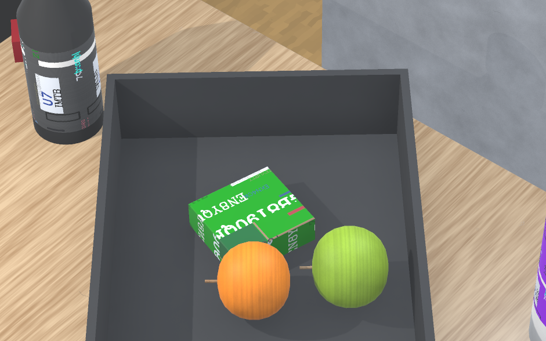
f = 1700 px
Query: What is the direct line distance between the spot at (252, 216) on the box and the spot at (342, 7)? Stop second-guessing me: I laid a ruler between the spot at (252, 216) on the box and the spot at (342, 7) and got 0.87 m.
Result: 0.87 m
